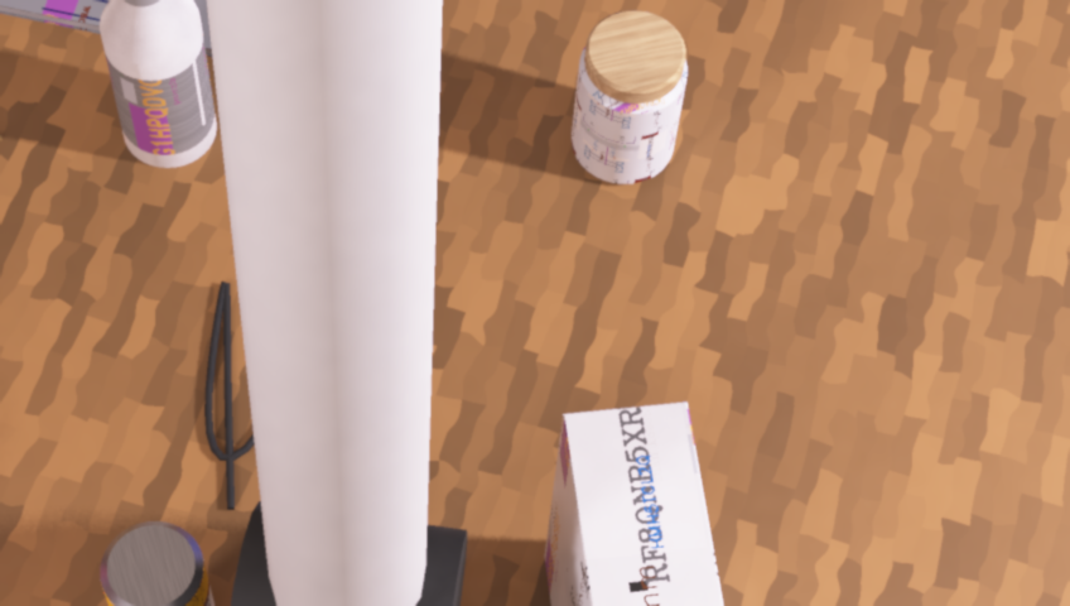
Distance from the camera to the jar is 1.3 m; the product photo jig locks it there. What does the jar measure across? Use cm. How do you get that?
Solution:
Distance = 130.0 cm, as given
Endpoints: (577, 89), (680, 104)
Apparent span = √((680 − 577)² + (104 − 89)²) = 104 px
Focal length ≈ 2190 px
Real span = distance × apparent span ÷ focal length = 130.0 × 104 ÷ 2190 = 6.2 cm
